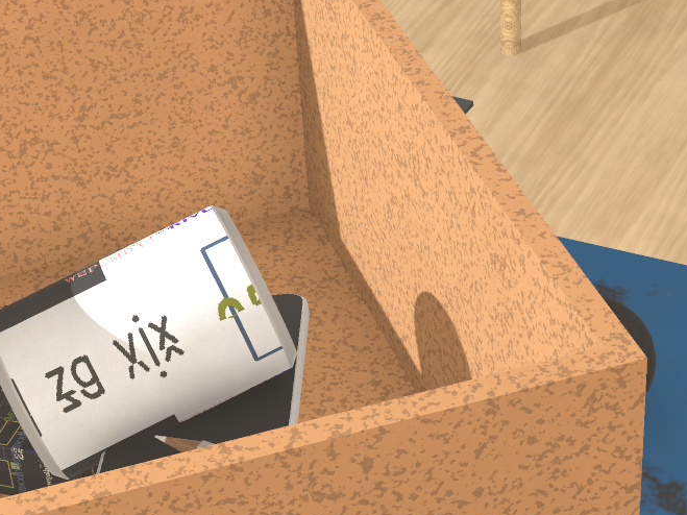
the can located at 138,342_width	0.072 m
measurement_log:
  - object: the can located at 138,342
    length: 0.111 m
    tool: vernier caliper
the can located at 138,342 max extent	0.111 m
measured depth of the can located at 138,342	0.774 m
